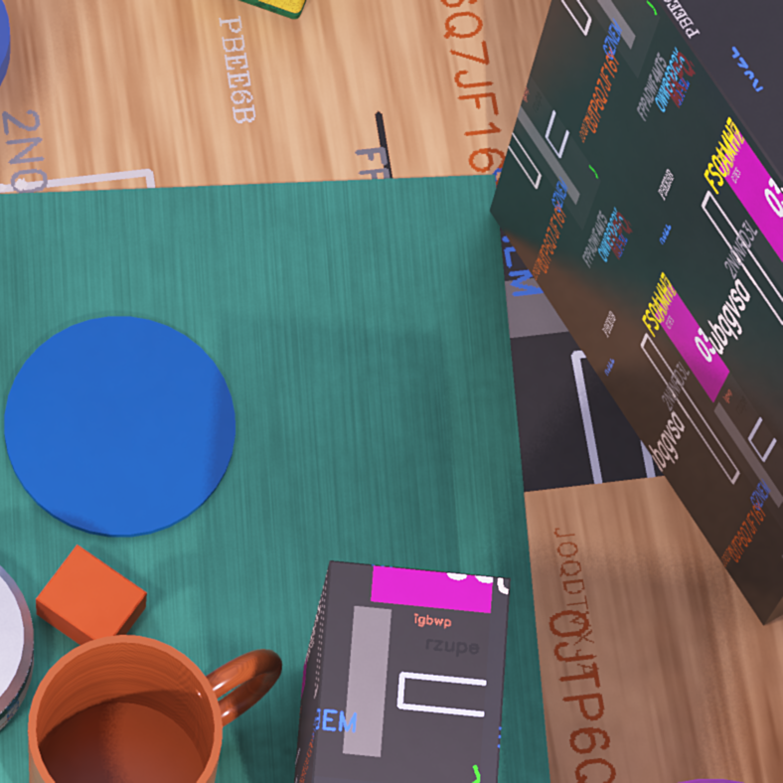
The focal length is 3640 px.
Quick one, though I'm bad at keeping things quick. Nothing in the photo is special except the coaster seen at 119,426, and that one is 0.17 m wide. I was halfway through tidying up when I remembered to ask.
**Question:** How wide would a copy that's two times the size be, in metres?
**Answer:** 0.34 m

